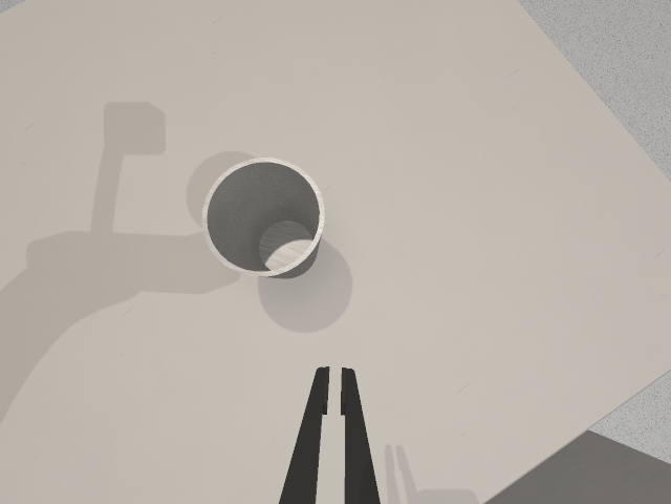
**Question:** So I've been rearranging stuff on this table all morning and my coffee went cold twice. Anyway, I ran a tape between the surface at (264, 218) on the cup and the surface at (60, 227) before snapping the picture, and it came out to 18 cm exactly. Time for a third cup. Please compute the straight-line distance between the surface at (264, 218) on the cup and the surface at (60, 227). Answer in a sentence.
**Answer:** Taking depth into account, the surface at (264, 218) on the cup and the surface at (60, 227) are 18 cm apart.

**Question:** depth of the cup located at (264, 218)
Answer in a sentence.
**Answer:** The cup located at (264, 218) has a depth from the camera of 32.4 cm.

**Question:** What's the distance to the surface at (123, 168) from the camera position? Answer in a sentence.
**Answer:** The camera sees the surface at (123, 168) at a depth of 35.8 cm.

